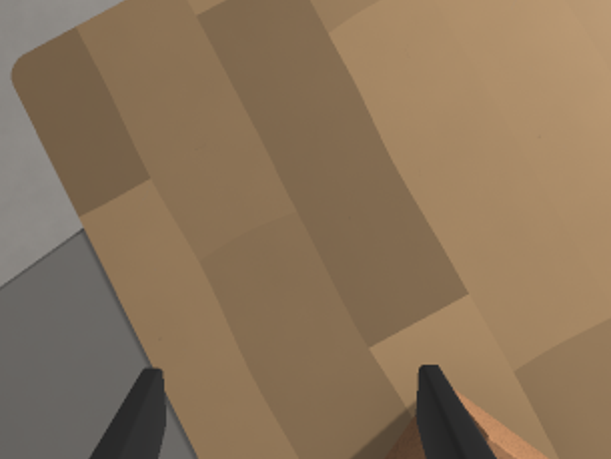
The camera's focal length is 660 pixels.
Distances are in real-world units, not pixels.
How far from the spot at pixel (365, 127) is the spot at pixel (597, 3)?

0.127 metres

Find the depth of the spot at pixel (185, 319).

0.318 metres

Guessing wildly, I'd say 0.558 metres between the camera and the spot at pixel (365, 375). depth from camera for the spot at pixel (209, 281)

0.318 metres

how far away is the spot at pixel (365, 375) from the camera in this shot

0.315 metres

